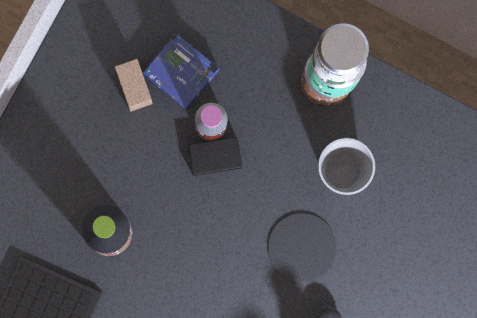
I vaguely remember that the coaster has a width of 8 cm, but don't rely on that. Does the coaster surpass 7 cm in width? yes
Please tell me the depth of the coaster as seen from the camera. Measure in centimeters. The depth is 278 cm.
